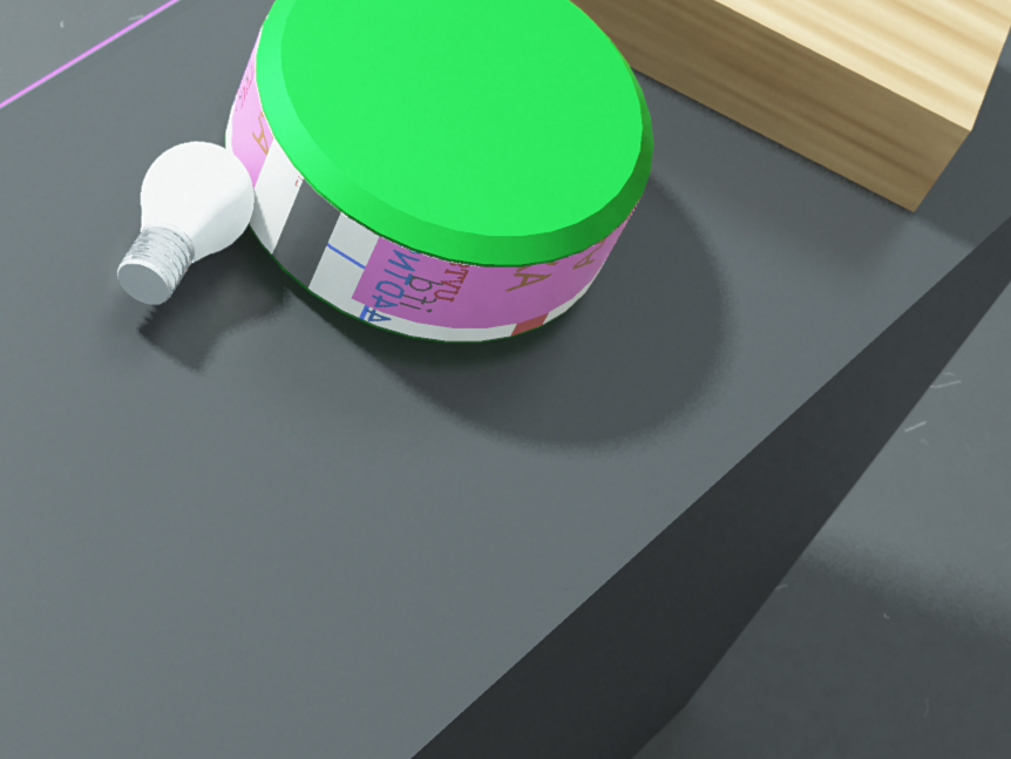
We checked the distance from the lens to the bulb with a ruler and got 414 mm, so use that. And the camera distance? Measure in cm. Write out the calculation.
Distance = 41.4 cm, as given
No estimate is needed, so the answer is 41.4 cm.
